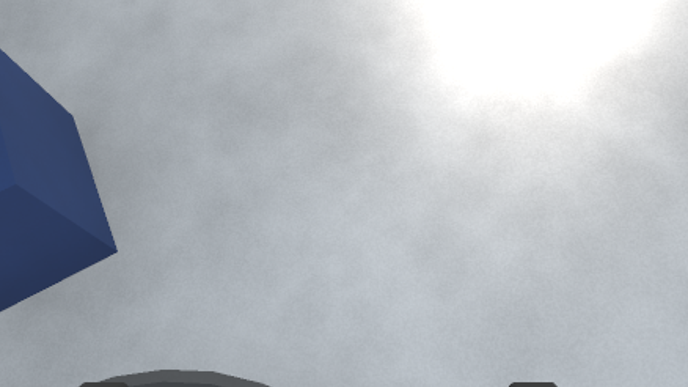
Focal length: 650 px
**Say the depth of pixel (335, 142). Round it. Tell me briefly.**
The camera is 22 cm from pixel (335, 142).

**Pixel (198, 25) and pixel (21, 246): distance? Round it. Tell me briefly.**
That's roughly 11 cm.

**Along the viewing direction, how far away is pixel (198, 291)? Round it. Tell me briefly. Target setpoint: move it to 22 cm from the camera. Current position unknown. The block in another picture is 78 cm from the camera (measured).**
Its depth is about 21 cm.

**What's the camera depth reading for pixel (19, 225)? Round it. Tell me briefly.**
Roughly 19 cm from the viewpoint.

